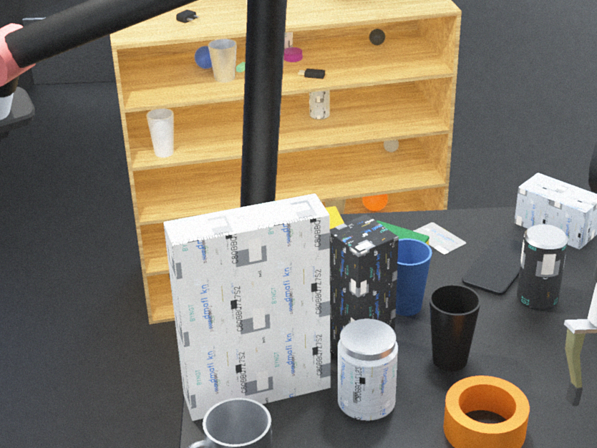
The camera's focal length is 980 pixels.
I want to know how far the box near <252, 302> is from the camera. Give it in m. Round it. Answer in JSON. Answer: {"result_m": 1.3}
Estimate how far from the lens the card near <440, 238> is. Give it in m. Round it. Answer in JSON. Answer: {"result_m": 1.7}
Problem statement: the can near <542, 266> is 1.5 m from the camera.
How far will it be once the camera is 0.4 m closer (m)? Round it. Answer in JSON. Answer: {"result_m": 1.1}
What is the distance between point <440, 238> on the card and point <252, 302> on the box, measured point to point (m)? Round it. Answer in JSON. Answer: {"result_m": 0.5}
